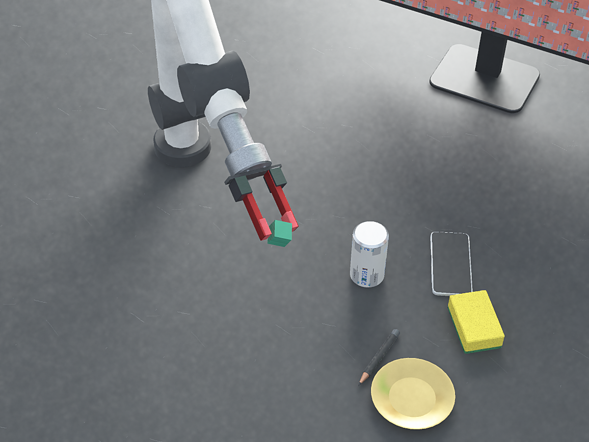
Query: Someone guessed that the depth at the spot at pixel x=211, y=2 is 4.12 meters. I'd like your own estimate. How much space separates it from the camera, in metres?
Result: 2.62 meters
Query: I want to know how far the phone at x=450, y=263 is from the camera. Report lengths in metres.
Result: 2.05 meters
